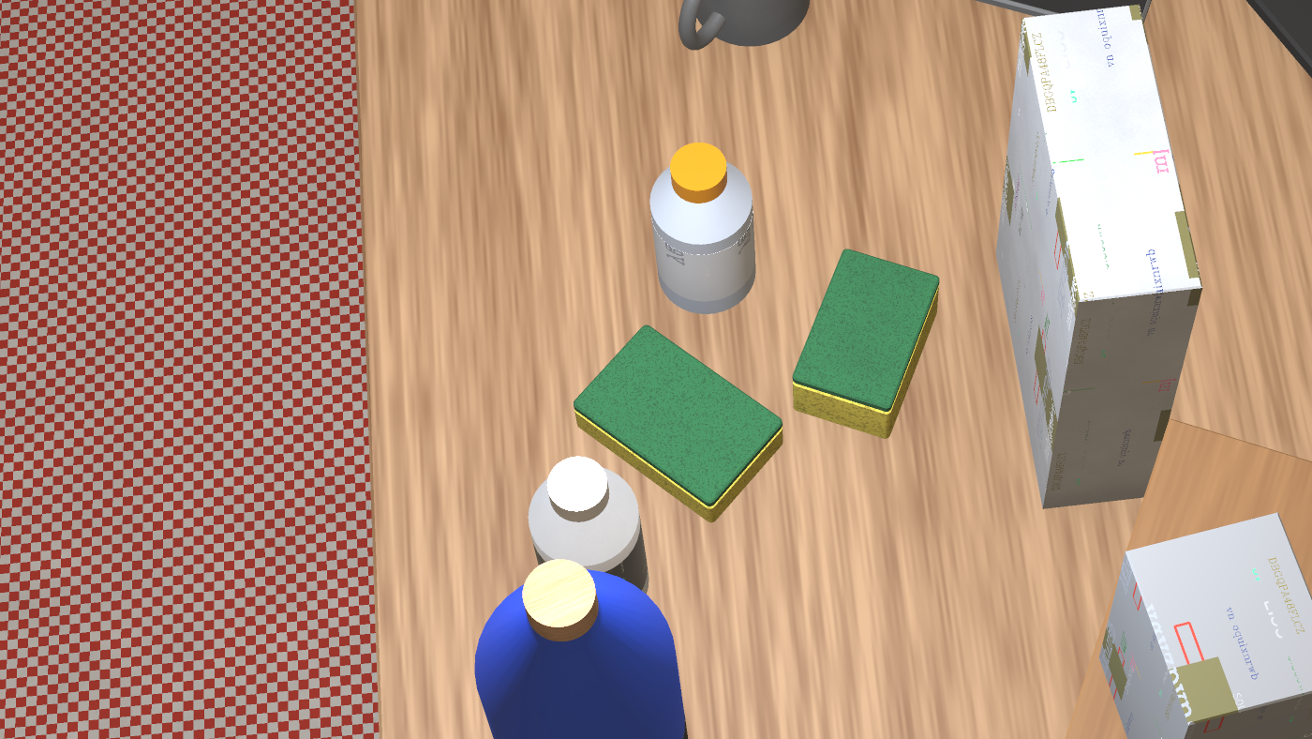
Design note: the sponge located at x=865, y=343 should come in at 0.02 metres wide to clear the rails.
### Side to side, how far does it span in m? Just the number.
0.06

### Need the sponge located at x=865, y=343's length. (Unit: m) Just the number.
0.09

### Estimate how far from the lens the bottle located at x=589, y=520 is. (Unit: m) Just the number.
1.32

